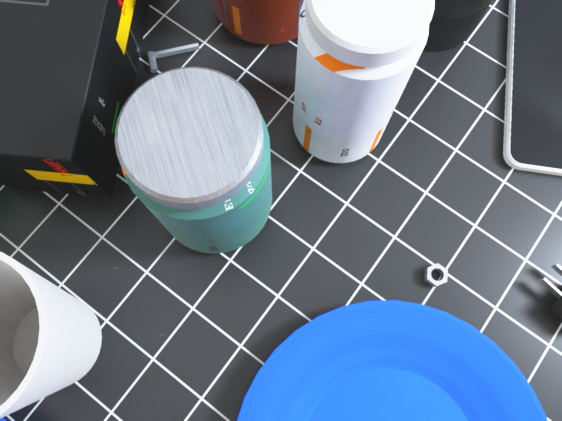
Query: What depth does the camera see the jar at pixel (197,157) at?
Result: ~23.2 cm.
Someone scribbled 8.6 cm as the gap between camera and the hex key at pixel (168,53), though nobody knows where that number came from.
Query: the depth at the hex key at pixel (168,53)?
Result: ~37 cm.
